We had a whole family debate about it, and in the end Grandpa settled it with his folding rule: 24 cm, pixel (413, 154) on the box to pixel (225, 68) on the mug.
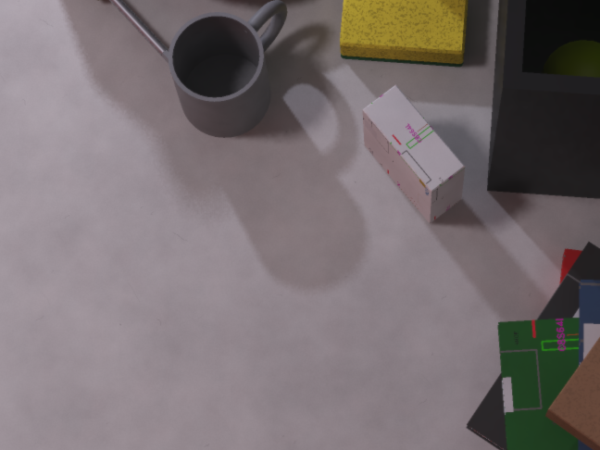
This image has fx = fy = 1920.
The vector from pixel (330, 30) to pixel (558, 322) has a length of 38 cm.
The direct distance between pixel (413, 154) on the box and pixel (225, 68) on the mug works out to 24 cm.
